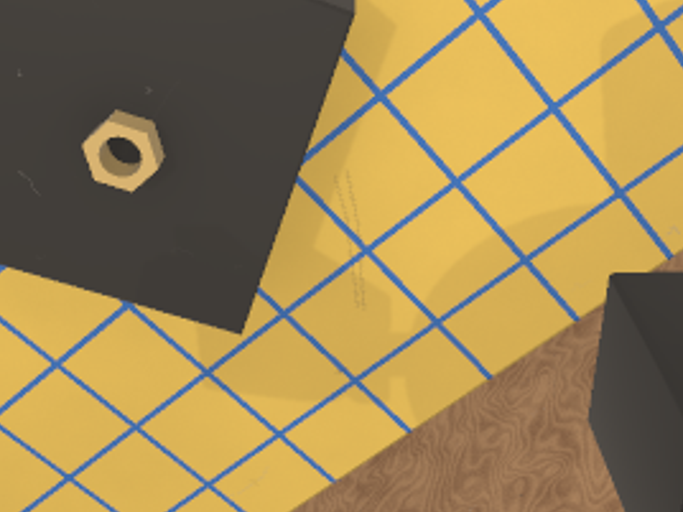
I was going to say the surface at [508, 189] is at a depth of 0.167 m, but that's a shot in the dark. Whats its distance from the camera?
About 0.203 m.
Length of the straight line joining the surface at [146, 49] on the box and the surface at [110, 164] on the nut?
About 0.024 m.
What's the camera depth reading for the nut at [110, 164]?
About 0.17 m.
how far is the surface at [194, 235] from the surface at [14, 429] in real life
About 0.097 m.
